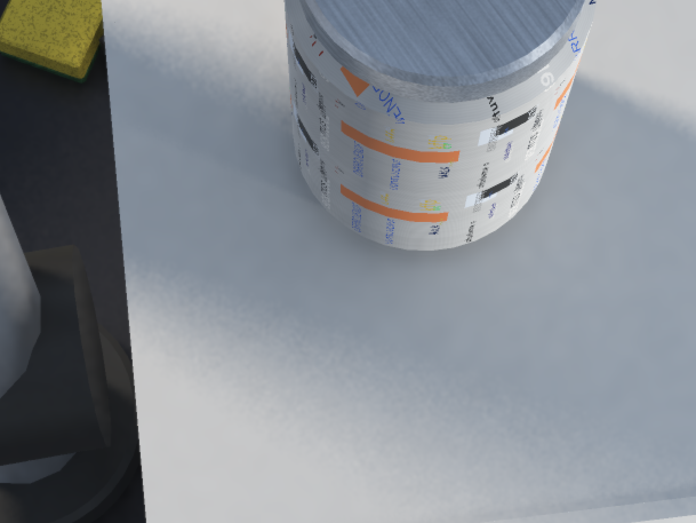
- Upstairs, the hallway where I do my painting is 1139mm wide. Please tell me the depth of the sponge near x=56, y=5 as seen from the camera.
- 1049mm
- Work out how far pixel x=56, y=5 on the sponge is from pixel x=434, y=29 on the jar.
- 632mm
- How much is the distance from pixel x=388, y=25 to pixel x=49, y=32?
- 621mm
